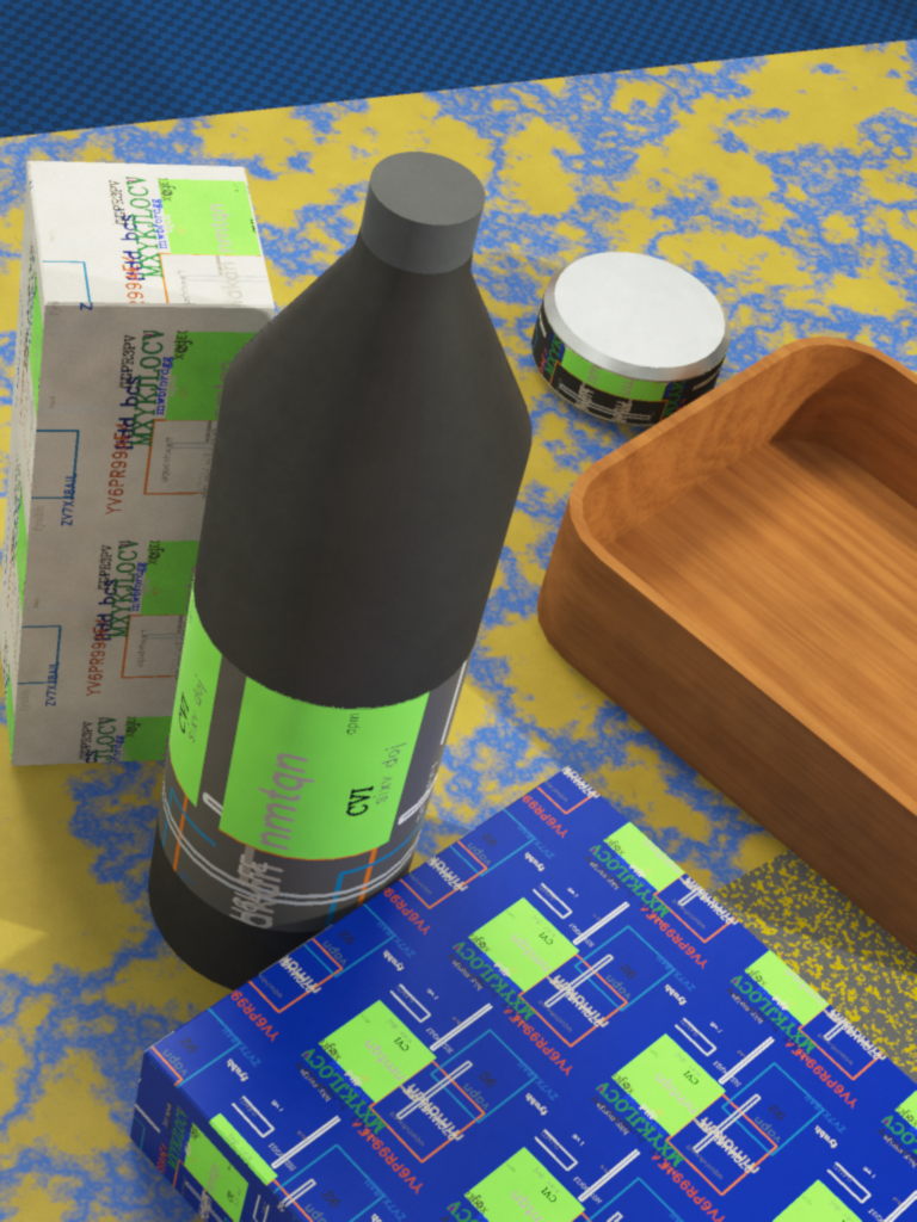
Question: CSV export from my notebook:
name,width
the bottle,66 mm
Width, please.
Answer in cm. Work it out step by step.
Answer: Actual size = 6.6 cm (given)
So the width is 6.6 cm.
